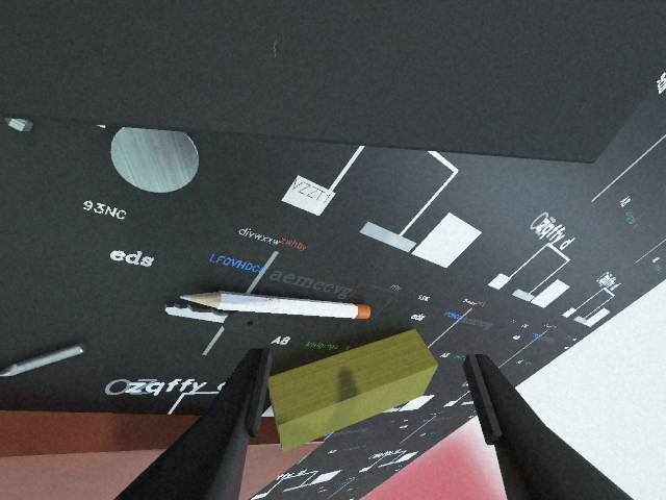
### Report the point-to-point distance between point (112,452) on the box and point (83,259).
around 12.2 cm

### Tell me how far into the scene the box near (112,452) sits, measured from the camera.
around 18.1 cm

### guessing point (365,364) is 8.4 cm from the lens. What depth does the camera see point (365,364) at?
around 24.6 cm

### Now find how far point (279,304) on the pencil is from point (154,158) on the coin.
around 9.3 cm

